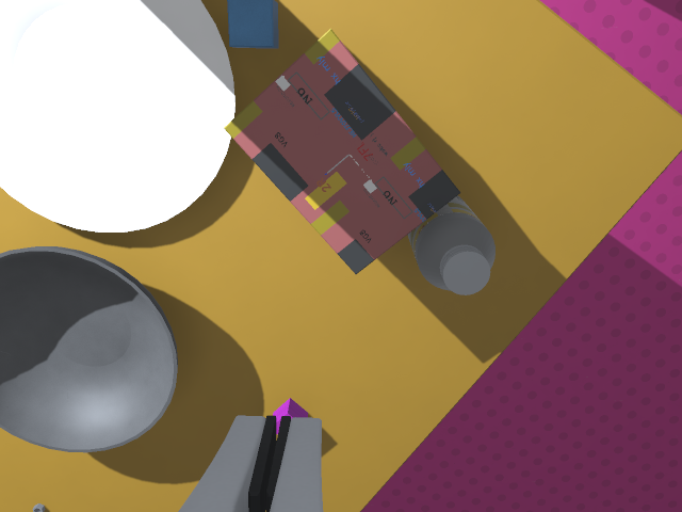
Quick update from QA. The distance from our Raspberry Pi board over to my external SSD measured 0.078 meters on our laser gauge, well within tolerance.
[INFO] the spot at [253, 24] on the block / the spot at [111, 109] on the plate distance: 0.136 meters
